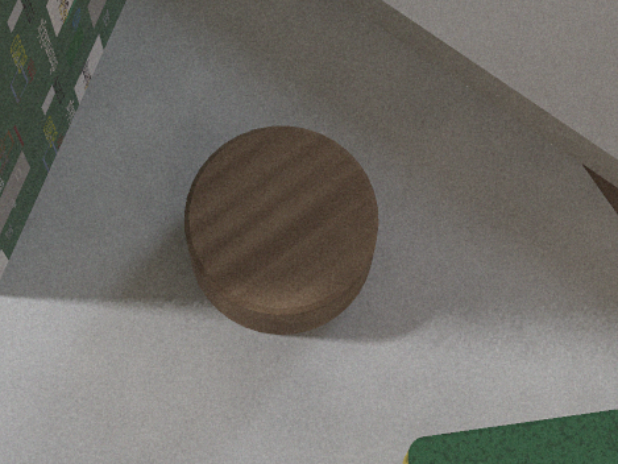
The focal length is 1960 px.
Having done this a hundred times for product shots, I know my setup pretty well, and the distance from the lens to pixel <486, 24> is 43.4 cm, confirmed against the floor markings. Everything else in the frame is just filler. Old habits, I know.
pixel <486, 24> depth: 43.4 cm
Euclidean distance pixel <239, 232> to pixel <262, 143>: 2 cm
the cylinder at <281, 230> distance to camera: 41.4 cm
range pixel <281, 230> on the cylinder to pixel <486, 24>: 6.7 cm
